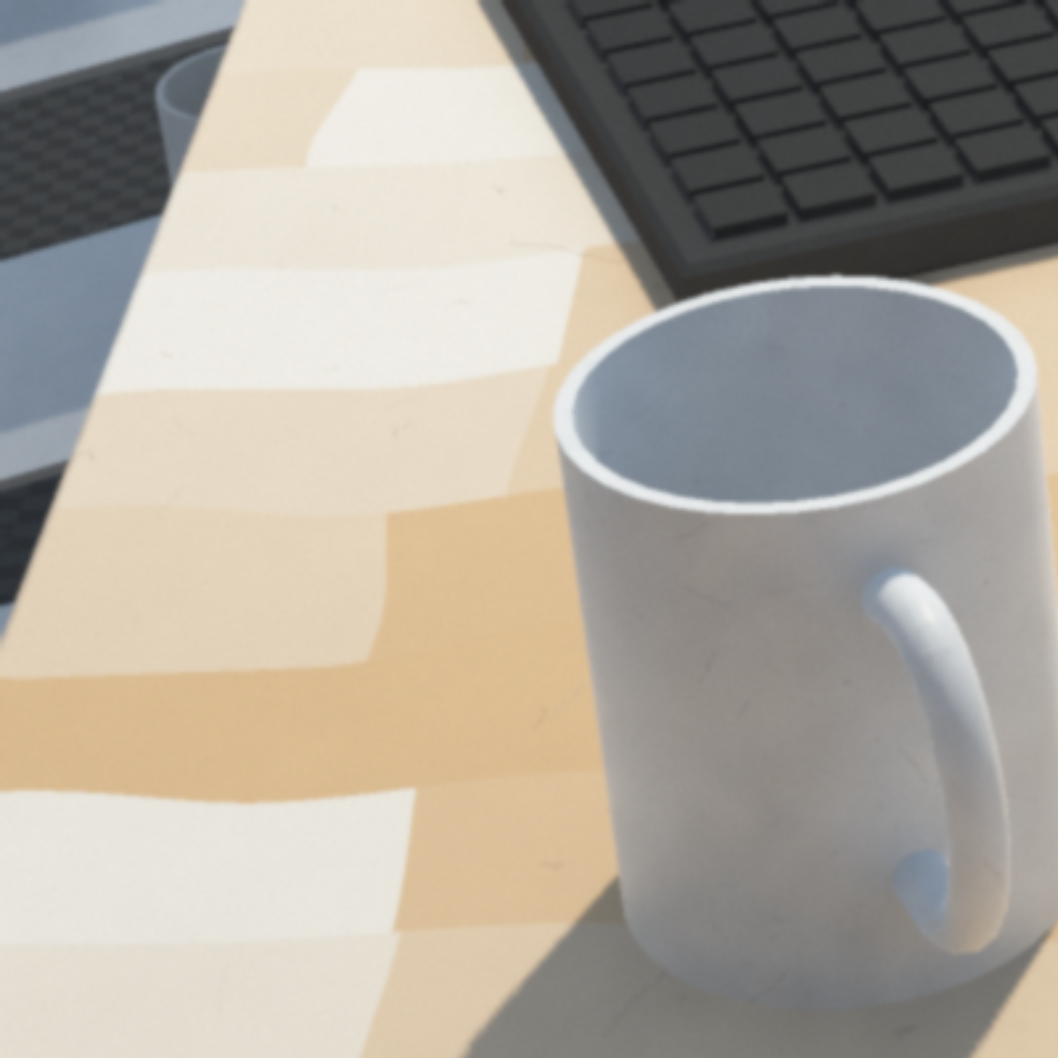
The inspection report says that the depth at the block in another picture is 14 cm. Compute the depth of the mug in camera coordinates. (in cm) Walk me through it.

True size ~ 12.4 cm
Opposite edges: (780, 280), (871, 1002)
Size in pixels = sqrt((871 - 780)**2 + (1002 - 280)**2) = 728 px
Focal length ~ 5560 px
Distance = focal length * true size / size in pixels = 5560 * 12.4 / 728 = 94.7 cm
